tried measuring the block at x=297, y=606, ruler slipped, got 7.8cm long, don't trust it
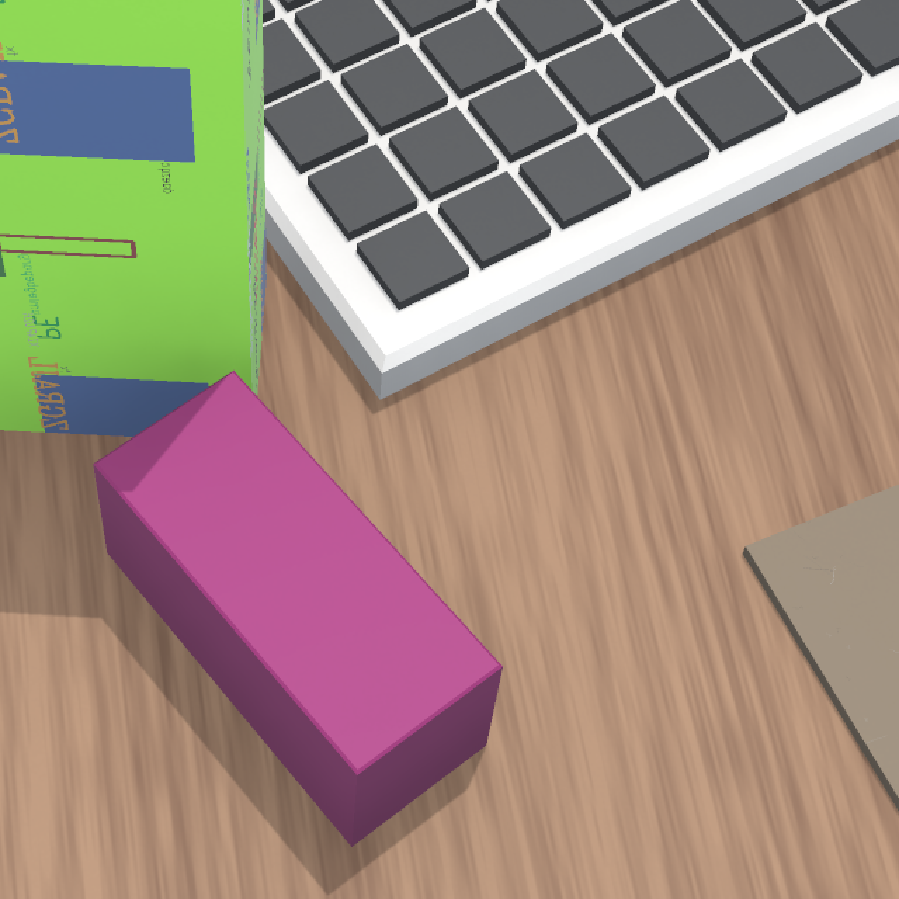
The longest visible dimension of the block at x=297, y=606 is 8cm.
